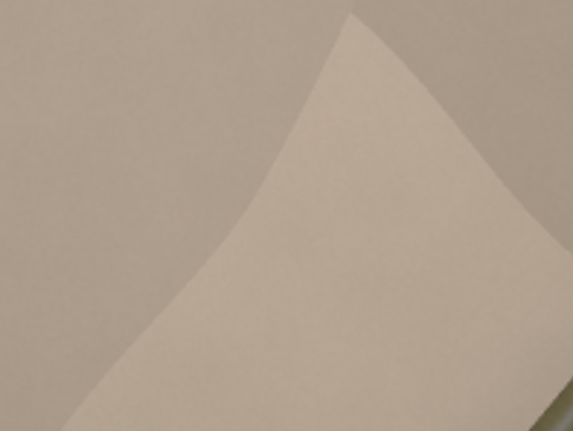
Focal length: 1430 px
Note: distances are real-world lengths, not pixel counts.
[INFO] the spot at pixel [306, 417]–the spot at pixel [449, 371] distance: 20 mm
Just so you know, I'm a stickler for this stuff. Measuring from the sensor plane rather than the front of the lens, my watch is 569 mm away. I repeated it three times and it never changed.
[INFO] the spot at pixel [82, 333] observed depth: 188 mm
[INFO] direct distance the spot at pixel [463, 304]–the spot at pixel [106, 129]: 51 mm
